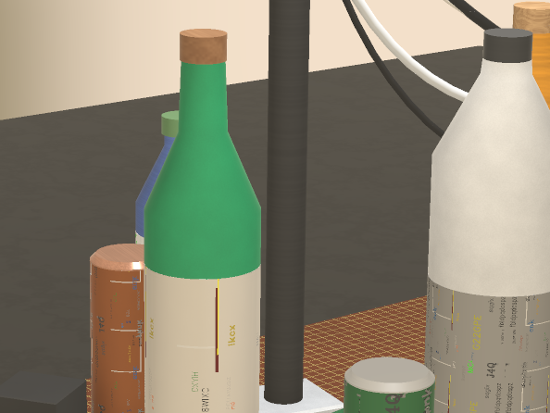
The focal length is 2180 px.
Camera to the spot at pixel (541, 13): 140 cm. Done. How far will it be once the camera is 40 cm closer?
100 cm
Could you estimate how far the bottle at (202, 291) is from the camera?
137 cm
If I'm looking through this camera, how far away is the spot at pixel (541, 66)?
140 cm
